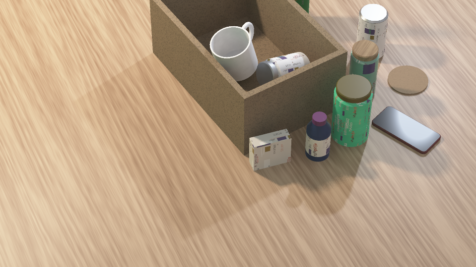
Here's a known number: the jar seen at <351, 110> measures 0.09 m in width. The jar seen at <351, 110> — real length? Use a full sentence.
Along its longest axis, the jar seen at <351, 110> measures 0.18 m.
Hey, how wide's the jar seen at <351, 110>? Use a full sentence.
The jar seen at <351, 110> measures 0.09 m across.
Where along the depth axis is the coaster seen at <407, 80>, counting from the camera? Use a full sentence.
In camera coordinates, the coaster seen at <407, 80> has a depth of 3.23 m.
